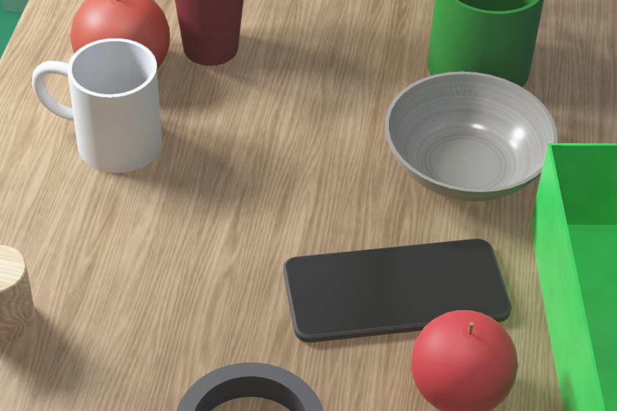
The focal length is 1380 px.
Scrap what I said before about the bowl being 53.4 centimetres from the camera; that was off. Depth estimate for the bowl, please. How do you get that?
Physical span ≈ 13.3 cm
Edges: (395, 97), (541, 172)
Apparent span = √((541 − 395)² + (172 − 97)²) = 164 px
Depth = focal length × physical span ÷ apparent span = 1380 × 13.3 ÷ 164 = 111.9 cm
